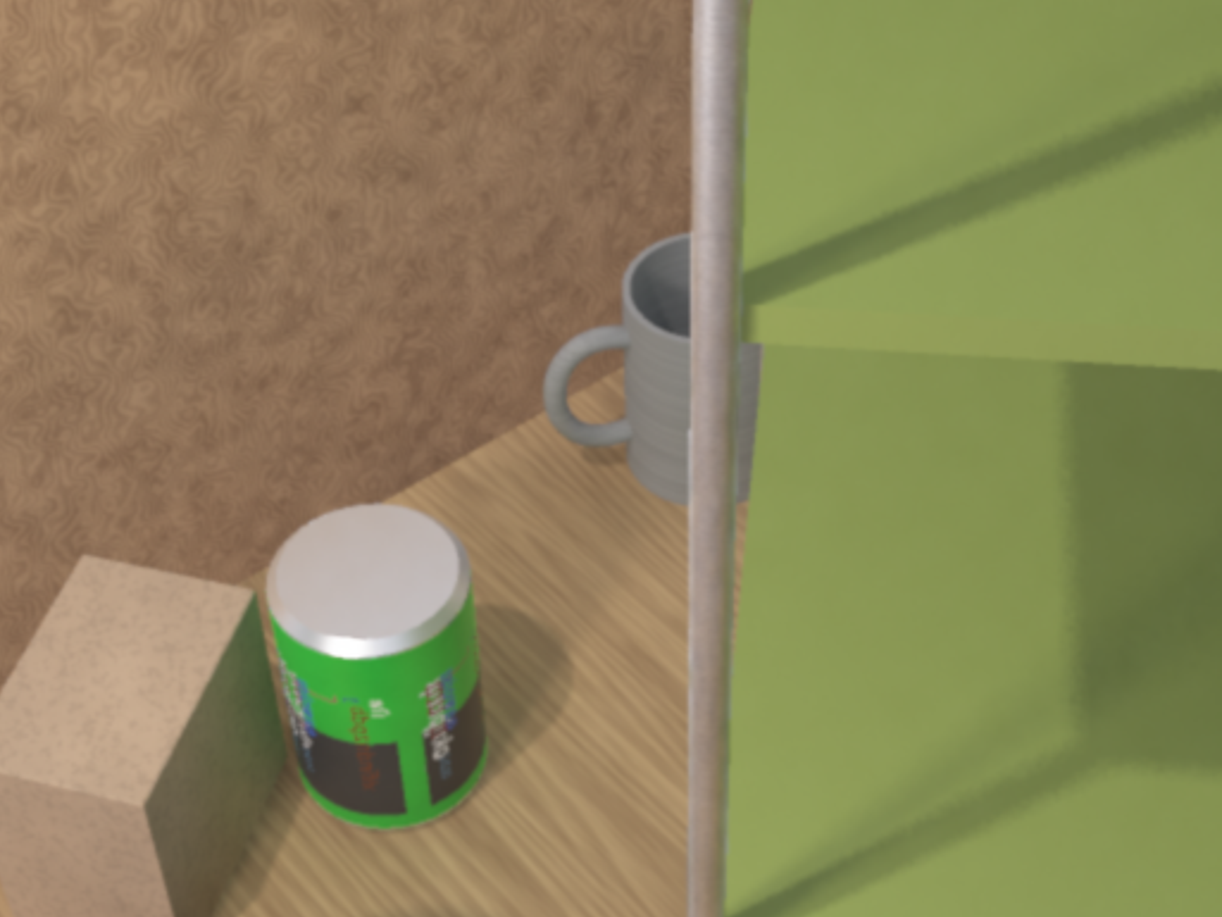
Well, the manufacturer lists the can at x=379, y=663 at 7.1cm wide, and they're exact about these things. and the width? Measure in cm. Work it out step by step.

True size = 7.1 cm (from the question)
So the width is 7.1 cm.
